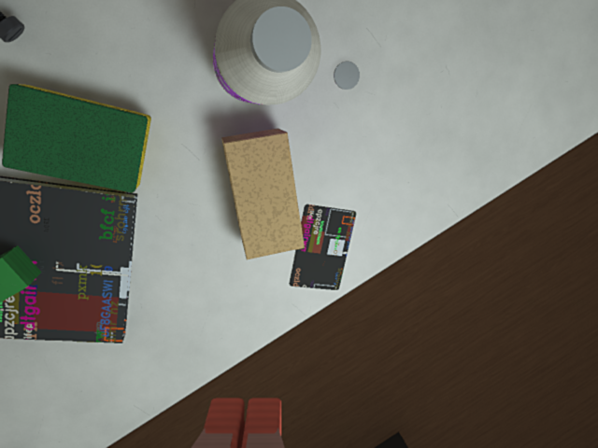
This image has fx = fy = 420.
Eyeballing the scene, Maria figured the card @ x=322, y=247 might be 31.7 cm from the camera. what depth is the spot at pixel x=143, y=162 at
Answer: 35.6 cm.
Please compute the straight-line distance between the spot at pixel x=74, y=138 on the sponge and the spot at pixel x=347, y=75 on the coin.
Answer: 23 cm.
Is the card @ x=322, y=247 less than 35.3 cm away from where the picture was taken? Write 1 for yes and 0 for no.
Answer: 0
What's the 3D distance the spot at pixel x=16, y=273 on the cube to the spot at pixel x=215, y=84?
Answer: 21.6 cm.
